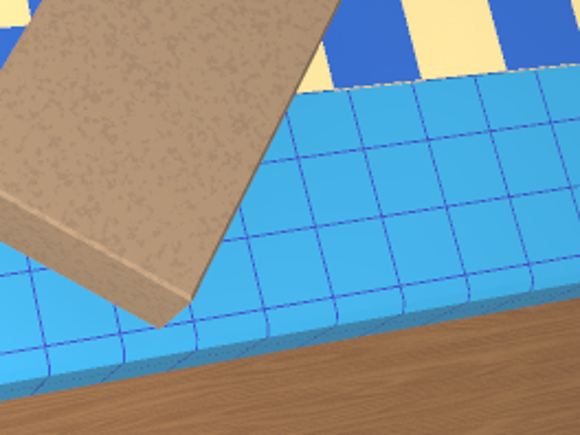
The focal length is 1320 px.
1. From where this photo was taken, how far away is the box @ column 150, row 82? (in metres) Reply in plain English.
That's 0.261 m.
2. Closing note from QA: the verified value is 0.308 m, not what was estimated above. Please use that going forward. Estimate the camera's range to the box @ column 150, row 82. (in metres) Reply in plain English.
Depth: 0.308 m.
